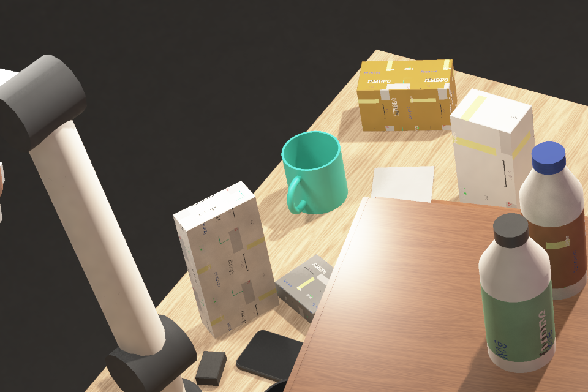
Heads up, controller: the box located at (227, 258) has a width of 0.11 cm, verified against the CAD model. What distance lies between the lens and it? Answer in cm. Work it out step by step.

0.11 cm can't be right, so I'll go by the picture.
Physical size ≈ 10.6 cm
Edges: (188, 270), (266, 249)
Apparent size = sqrt((266 - 188)^2 + (270 - 249)^2) = 81 px
Focal length ≈ 1760 px
Depth = focal length * physical size / apparent size = 1760 * 10.6 / 81 = 230.3 cm
